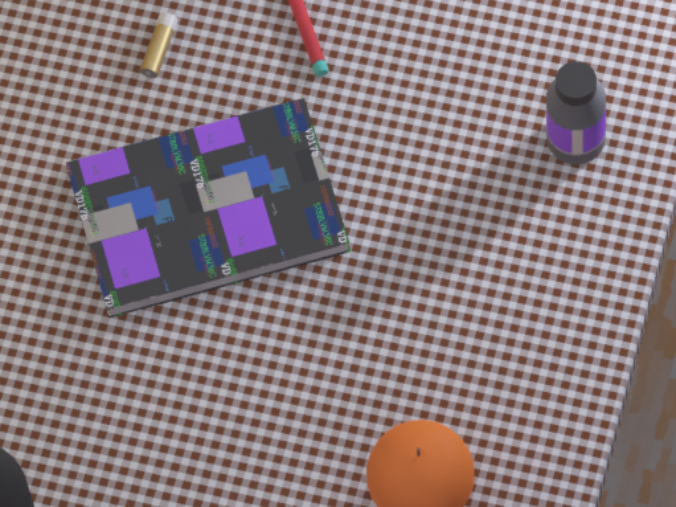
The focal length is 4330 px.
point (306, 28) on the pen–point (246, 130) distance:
0.1 m
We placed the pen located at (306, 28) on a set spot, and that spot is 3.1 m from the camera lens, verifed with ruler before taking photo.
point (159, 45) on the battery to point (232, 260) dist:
0.2 m
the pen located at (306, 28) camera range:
3.1 m
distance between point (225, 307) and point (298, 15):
0.2 m
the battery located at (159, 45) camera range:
3.1 m
